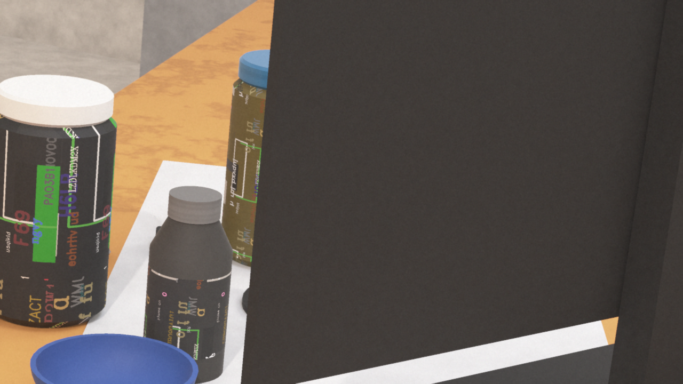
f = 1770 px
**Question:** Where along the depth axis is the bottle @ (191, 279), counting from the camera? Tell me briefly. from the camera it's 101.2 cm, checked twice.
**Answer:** Based on your figure, 101.2 cm.

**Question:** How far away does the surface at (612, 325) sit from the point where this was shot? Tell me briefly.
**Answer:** The camera is 119.6 cm from the surface at (612, 325).

